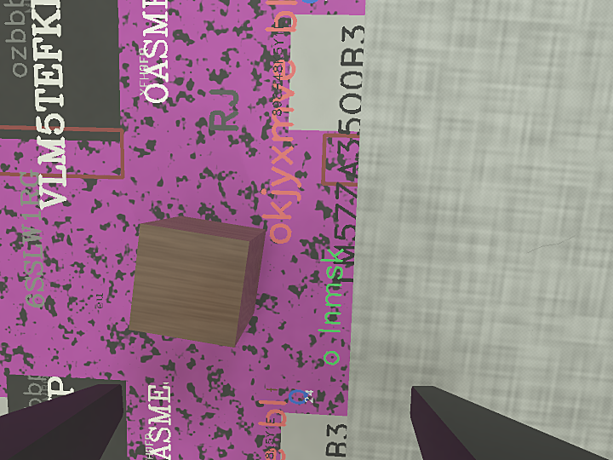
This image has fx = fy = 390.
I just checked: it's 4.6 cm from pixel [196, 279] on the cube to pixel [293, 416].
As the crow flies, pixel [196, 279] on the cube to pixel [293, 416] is 4.6 cm.
